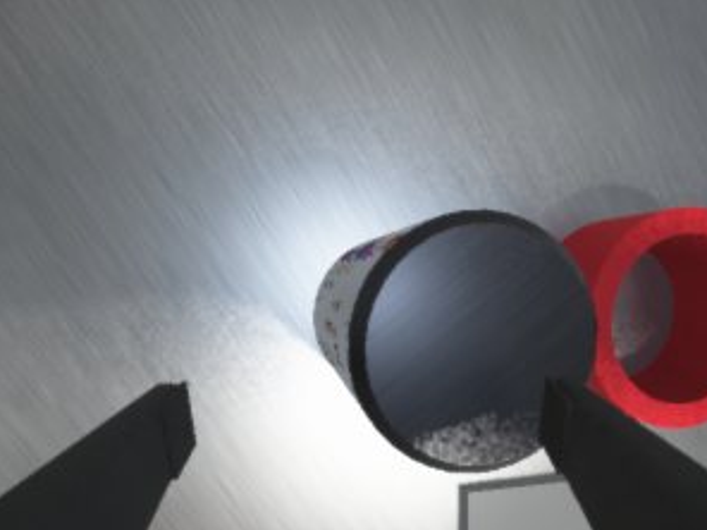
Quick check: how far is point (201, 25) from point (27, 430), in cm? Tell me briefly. Straight line: 18.9 cm.
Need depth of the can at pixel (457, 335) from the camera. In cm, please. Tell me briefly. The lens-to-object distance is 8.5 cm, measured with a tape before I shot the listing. It's 8.5 cm, as stated.
